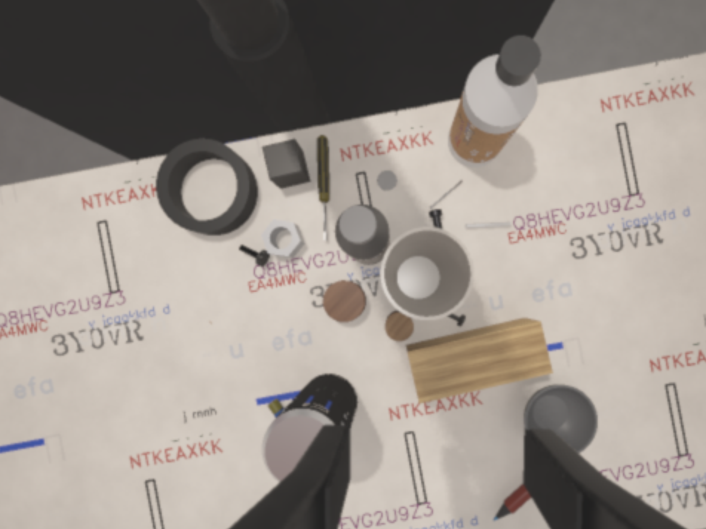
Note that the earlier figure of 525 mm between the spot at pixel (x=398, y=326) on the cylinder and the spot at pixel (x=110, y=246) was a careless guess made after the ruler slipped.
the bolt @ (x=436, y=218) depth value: 373 mm.
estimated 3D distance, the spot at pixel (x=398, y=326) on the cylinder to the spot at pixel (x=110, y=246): 350 mm.
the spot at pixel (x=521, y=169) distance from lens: 376 mm.
